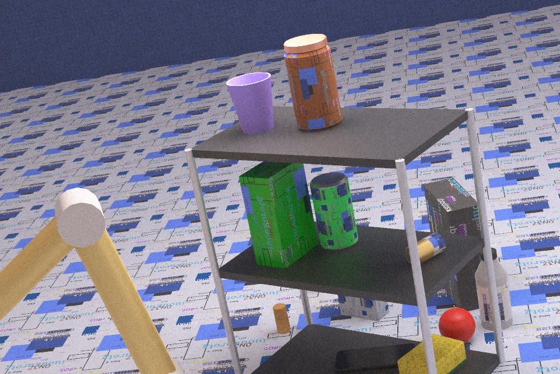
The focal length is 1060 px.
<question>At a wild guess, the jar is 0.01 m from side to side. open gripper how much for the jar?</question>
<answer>0.07 m</answer>
